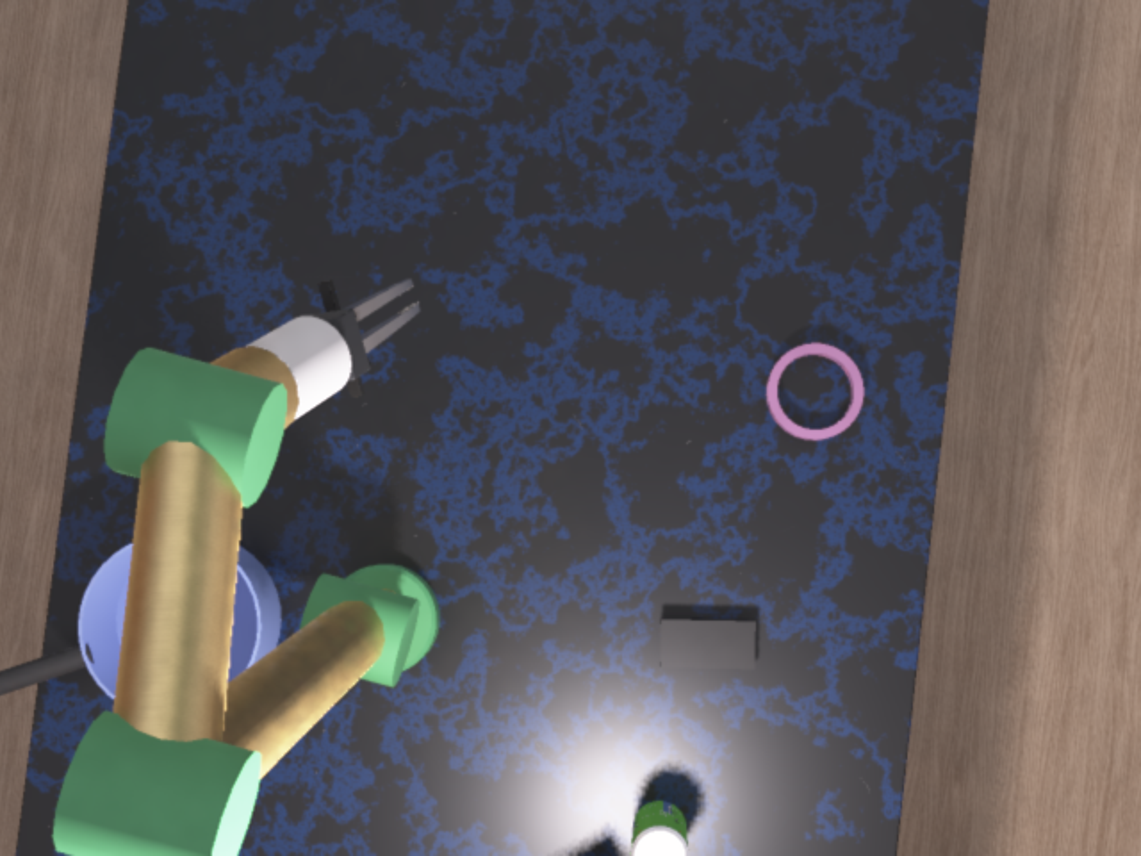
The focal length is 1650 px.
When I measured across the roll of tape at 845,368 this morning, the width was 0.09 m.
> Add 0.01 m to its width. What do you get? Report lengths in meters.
0.1
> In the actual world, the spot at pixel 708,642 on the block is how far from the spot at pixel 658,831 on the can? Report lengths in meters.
0.19
